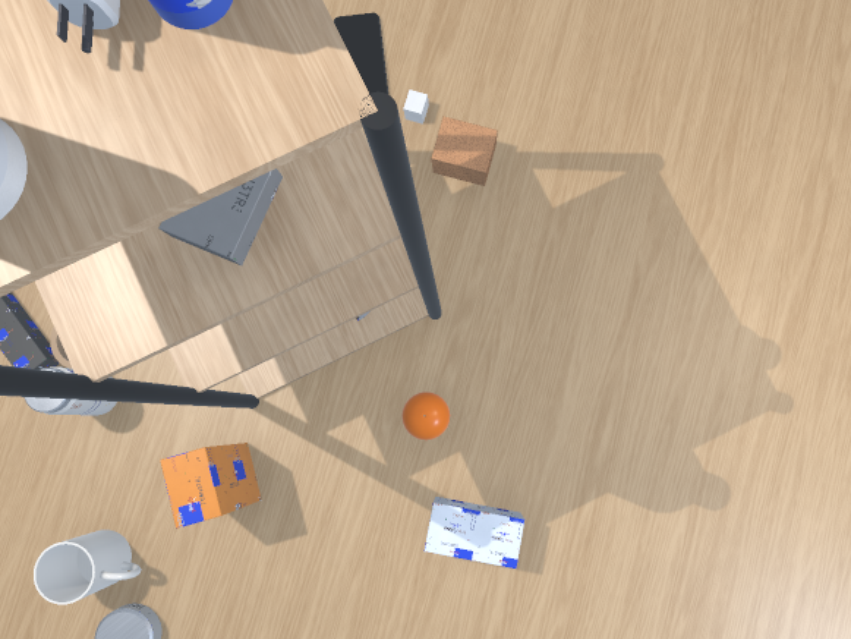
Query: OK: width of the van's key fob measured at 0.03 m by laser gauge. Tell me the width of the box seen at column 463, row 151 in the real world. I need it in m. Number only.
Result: 0.089
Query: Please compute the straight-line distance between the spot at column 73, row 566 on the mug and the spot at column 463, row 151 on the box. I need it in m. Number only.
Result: 0.849
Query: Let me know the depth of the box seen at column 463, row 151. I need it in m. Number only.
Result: 1.004
